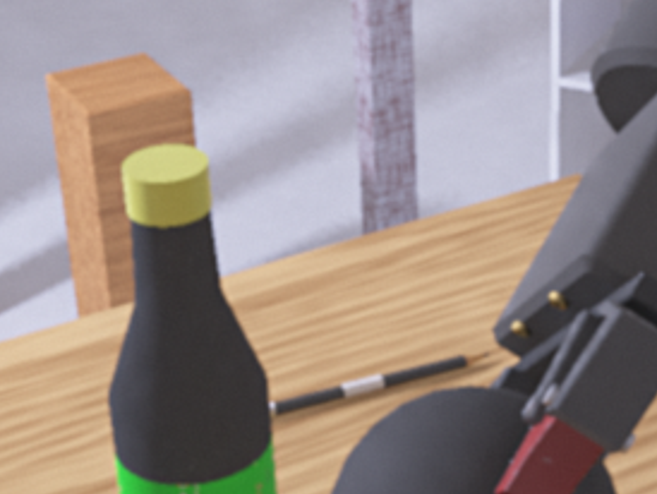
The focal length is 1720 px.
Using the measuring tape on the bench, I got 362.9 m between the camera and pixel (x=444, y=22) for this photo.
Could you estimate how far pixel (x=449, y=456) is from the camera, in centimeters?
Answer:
about 36 cm
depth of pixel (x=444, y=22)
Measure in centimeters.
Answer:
I think there's been a mix-up: it looks like 362.9 cm, not 362.9 m.
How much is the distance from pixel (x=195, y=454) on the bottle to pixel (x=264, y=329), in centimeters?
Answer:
about 32.5 cm
